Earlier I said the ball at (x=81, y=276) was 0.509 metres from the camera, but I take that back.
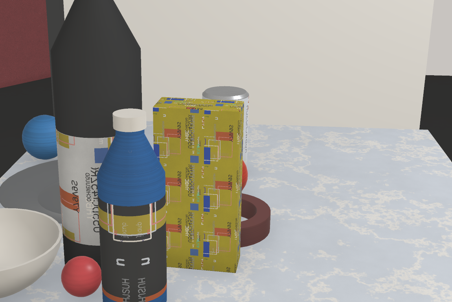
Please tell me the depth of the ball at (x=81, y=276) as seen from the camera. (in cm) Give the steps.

Real span: about 3.8 cm
Opposite edges: (61, 277), (101, 275)
Apparent span = sqrt((101 - 61)^2 + (277 - 275)^2) = 40 px
Focal length: about 680 px
Distance from the camera = focal length * real span / apparent span = 680 * 3.8 / 40 = 64.6 cm
